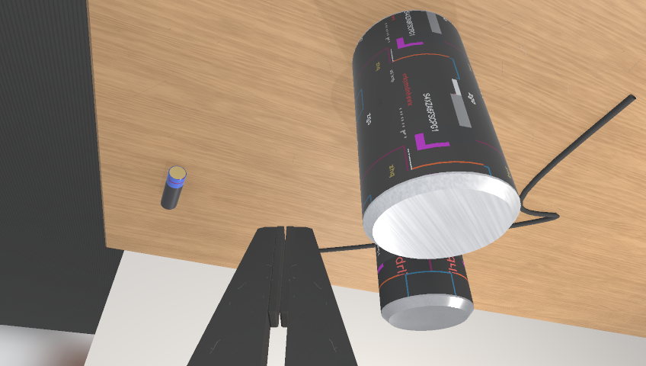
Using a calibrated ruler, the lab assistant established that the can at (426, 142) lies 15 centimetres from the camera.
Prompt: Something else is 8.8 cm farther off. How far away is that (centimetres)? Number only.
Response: 23.8

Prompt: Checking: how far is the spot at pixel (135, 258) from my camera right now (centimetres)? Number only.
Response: 66.2

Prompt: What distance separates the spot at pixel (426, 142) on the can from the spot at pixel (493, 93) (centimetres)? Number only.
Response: 13.6

